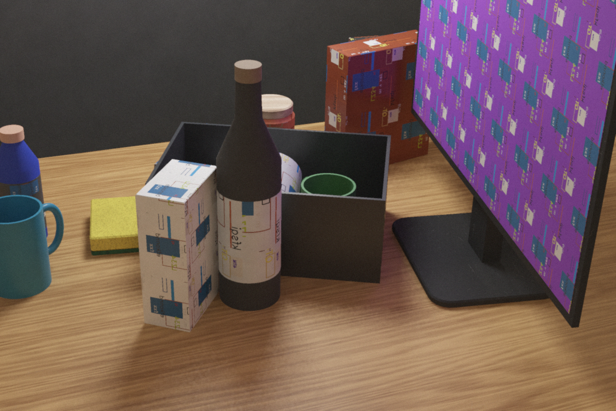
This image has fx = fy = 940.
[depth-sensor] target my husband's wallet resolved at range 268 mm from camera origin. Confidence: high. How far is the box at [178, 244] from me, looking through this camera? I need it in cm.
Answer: 104.4
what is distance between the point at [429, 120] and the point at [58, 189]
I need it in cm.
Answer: 56.5
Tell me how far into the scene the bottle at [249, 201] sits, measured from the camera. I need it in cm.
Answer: 106.9
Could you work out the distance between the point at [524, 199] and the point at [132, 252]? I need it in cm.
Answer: 52.3
